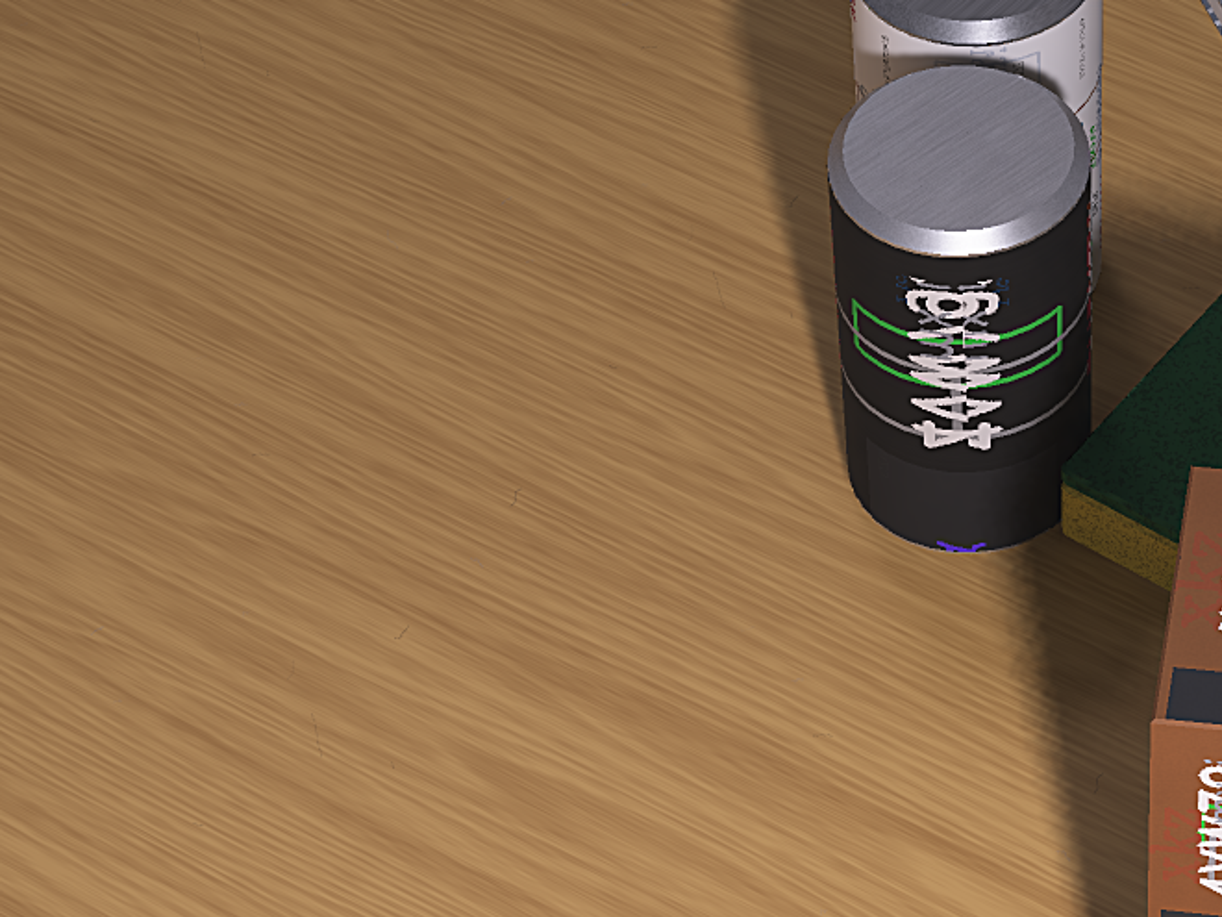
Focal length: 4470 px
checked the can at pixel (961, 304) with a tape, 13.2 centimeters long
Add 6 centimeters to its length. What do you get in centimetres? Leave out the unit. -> 19.2
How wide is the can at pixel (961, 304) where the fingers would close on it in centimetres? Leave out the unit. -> 6.4
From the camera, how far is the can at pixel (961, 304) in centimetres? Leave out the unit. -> 111.7
